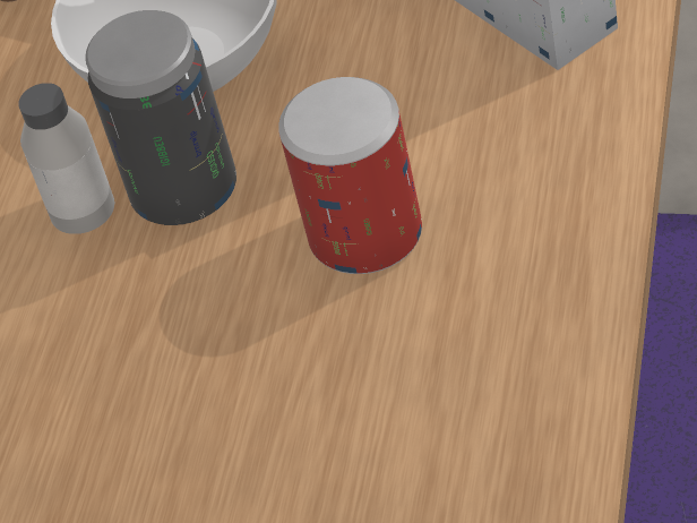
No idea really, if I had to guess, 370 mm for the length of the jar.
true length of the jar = 146 mm
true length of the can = 126 mm
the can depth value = 1186 mm
